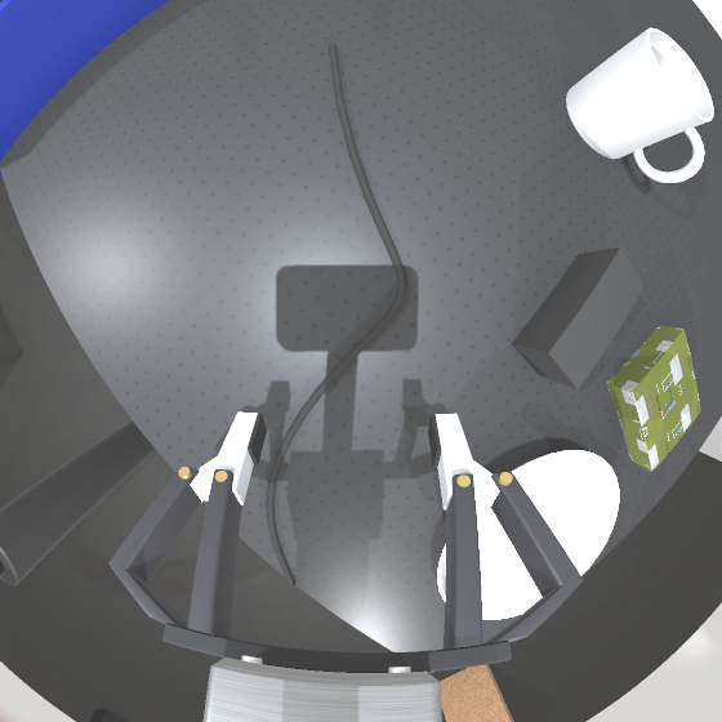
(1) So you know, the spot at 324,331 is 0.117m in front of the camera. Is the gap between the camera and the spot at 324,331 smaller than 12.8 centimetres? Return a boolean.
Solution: true
